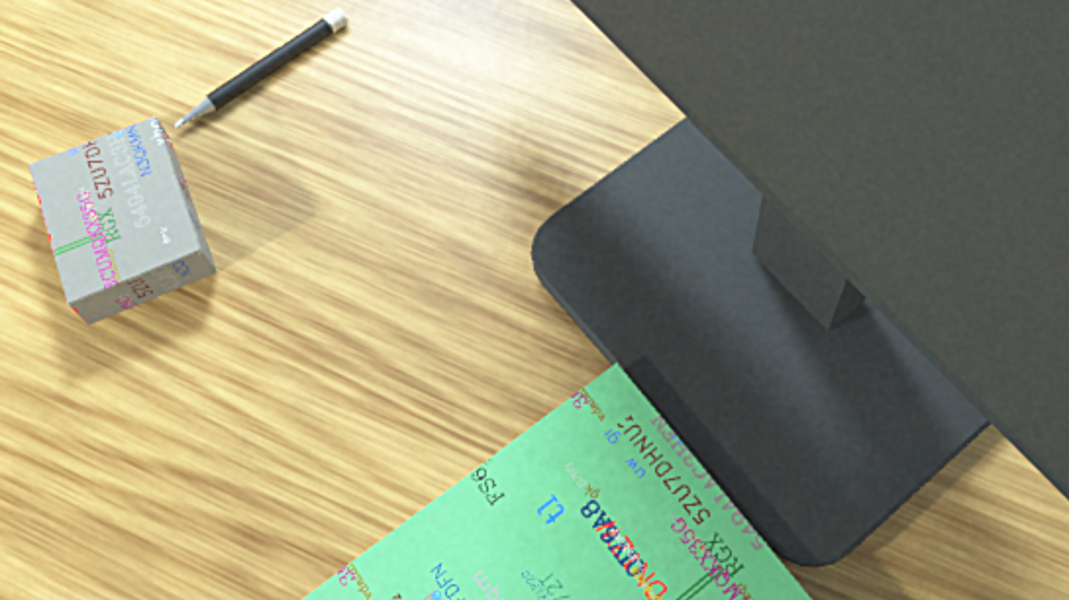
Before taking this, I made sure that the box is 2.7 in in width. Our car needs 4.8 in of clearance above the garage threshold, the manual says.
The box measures 2.7 in across.
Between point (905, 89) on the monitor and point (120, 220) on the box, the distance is 15.9 in.
